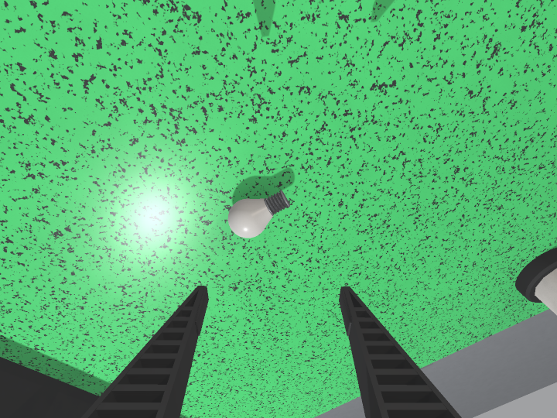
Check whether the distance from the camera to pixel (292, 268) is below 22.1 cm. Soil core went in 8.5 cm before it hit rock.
No

